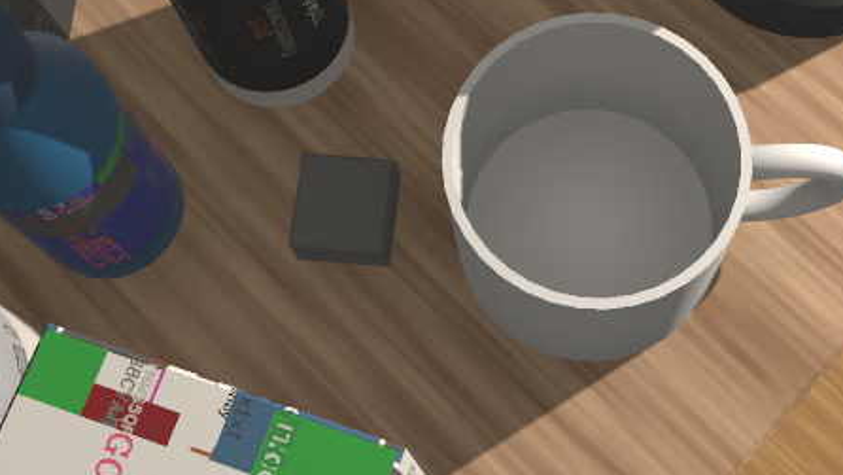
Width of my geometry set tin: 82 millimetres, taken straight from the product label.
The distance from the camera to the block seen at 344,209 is 457 millimetres.
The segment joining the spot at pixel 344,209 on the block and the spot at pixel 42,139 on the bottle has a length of 110 millimetres.
